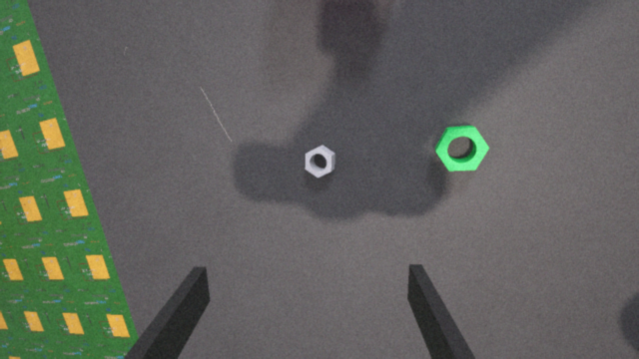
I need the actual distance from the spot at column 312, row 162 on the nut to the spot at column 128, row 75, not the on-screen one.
175 mm
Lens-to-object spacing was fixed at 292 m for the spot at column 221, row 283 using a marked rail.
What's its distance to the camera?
Roughly 292 mm. The 292 m figure must have the wrong number or unit.
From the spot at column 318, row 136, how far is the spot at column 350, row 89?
40 mm
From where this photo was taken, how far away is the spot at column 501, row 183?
204 mm
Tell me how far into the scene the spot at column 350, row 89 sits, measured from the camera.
217 mm
